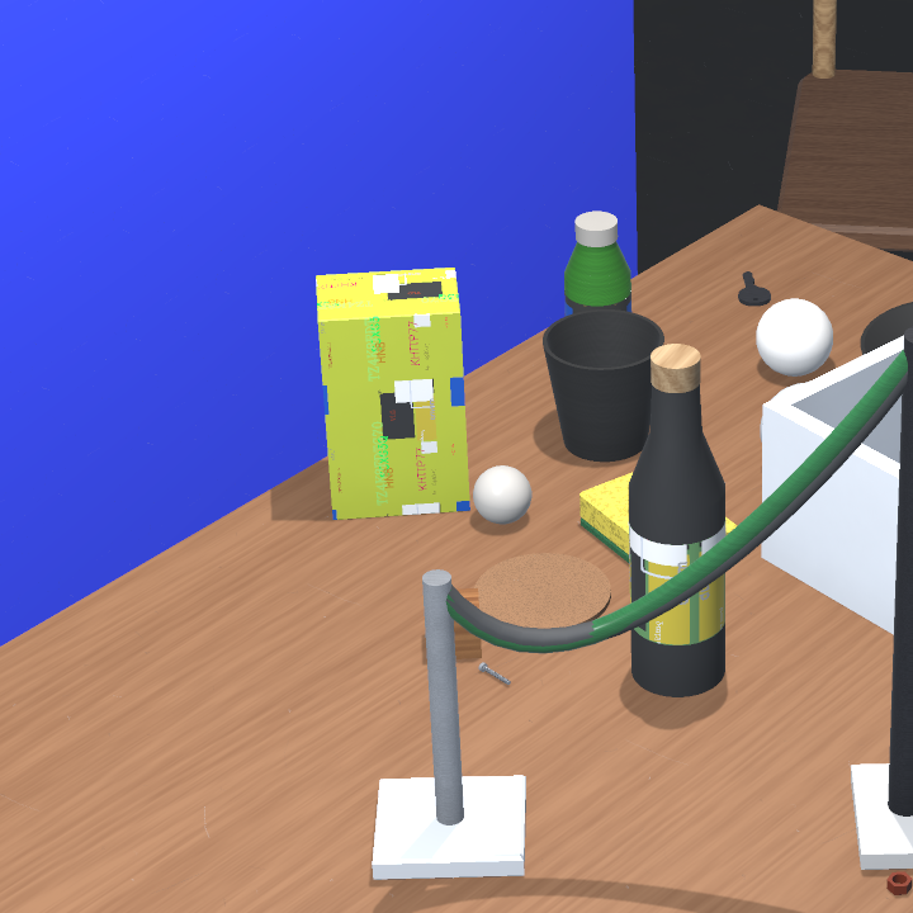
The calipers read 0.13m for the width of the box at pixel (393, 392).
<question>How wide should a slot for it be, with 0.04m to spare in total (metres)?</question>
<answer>0.17m</answer>
